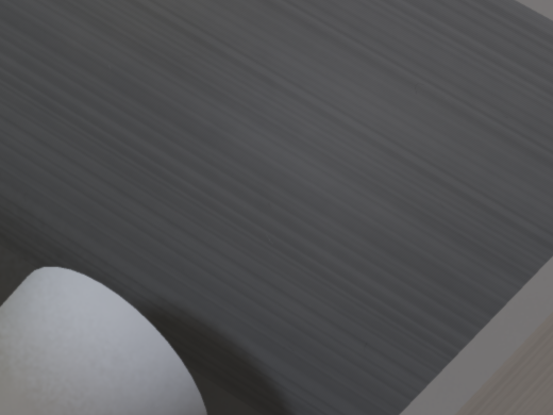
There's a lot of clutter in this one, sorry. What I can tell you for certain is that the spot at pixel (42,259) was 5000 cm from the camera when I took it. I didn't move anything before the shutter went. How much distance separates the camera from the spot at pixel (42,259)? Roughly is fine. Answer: Roughly 84 cm. The 5000 cm figure must have the wrong number or unit.
